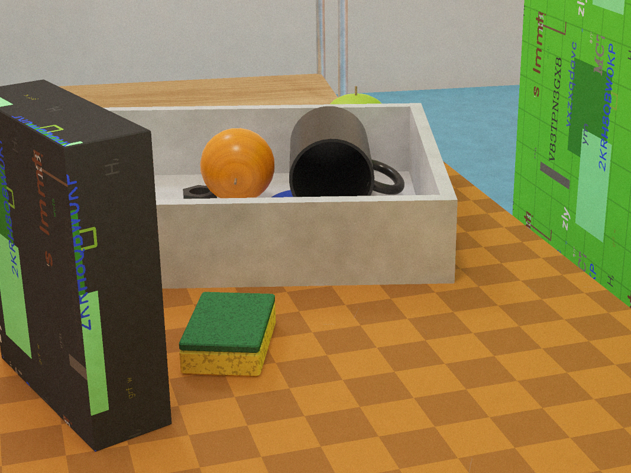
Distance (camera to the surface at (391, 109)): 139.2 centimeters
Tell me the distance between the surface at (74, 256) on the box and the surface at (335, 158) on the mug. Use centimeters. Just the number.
62.4
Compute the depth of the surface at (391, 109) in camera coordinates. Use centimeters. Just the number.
139.2
